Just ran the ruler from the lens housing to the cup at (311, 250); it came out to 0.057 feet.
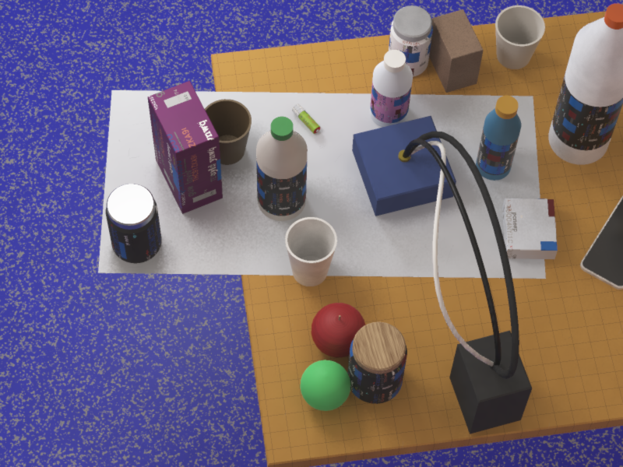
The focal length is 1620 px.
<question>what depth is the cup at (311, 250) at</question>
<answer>That 0.057 feet doesn't fit this picture. I'd estimate 7.4 feet.</answer>
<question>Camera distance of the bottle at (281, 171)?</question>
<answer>7.1 feet</answer>
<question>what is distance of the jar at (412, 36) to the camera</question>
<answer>7.6 feet</answer>
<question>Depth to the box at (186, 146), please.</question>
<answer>7.1 feet</answer>
